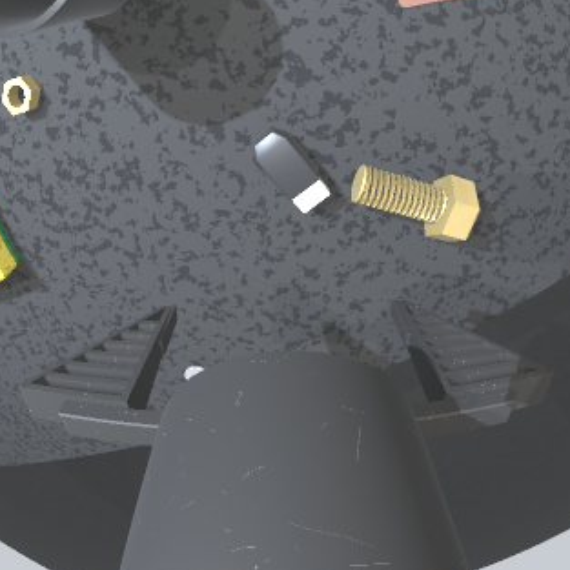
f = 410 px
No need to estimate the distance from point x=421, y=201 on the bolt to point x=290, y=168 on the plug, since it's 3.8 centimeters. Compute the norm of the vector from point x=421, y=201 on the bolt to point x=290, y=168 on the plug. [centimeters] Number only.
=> 3.8
